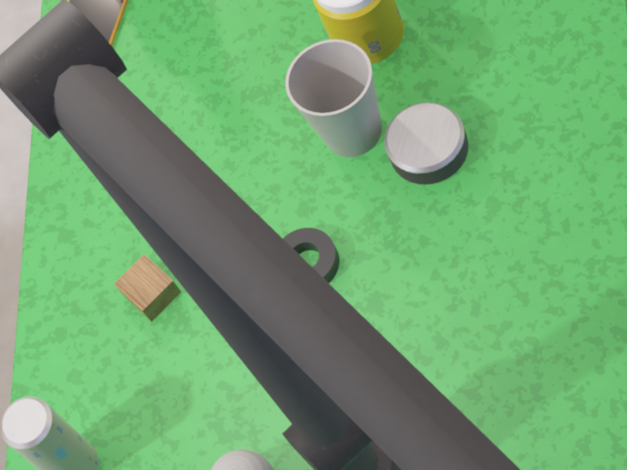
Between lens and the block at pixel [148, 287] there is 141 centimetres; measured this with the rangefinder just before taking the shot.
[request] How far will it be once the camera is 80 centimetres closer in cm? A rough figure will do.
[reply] 61 centimetres
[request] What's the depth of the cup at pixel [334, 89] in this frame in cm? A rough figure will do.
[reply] 144 centimetres
